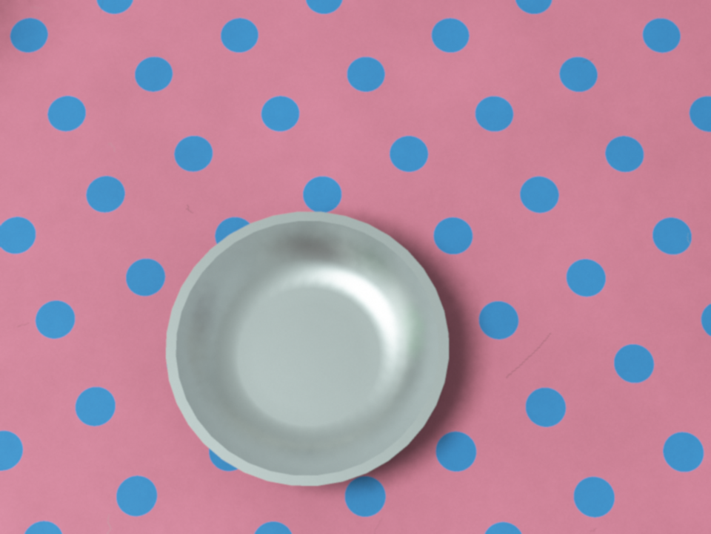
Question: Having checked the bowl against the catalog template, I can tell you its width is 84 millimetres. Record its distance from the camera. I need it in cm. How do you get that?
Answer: Actual span = 8.4 cm, as given
Endpoints: (166, 348), (448, 348)
Span in the image = 448 - 166 = 282 px
Focal length ≈ 1780 px
Depth = focal length × actual span / span in the image = 1780 × 8.4 / 282 = 53.0 cm
